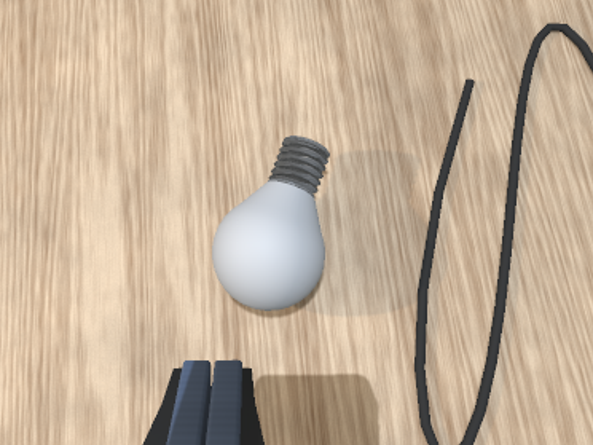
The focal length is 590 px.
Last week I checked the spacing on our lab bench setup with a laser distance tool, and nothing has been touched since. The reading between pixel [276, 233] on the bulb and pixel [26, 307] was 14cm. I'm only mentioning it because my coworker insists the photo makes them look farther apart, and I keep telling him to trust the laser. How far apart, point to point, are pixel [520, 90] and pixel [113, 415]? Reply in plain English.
Measured in 3D, the distance from pixel [520, 90] to pixel [113, 415] is 26.9cm.
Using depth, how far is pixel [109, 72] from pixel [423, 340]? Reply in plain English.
The segment joining pixel [109, 72] and pixel [423, 340] has a length of 22.1cm.
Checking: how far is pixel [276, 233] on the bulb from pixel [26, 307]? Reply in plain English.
In the real scene, pixel [276, 233] on the bulb and pixel [26, 307] are separated by 14cm, point to point.
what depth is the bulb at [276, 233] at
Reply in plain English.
In camera coordinates, the bulb at [276, 233] has a depth of 25.5cm.
